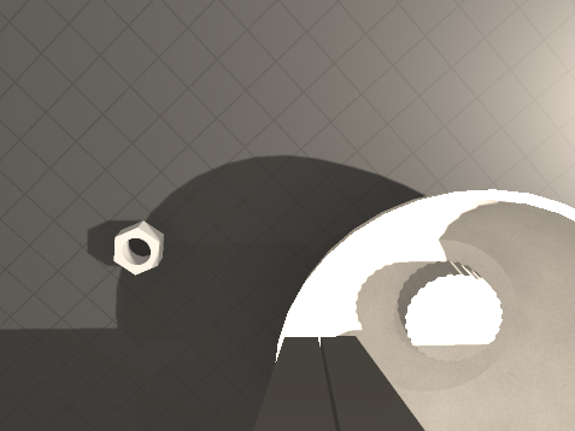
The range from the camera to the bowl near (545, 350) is 7.7 in.
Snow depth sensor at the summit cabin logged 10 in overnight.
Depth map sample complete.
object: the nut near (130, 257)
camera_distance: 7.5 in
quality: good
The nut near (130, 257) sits 7.5 in from the camera.
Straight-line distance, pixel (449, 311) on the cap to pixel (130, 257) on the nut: 4.6 in.
